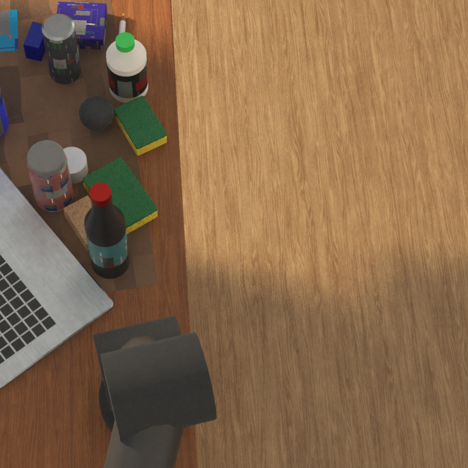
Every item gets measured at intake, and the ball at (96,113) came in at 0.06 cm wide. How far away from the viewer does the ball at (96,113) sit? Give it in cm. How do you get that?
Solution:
0.06 cm can't be right, so I'll go by the picture.
Actual size ≈ 5.5 cm
Edges: (79, 113), (113, 113)
Apparent size = 113 − 79 = 34 px
Focal length ≈ 1230 px
Depth = focal length × actual size ÷ apparent size = 1230 × 5.5 ÷ 34 = 199.0 cm
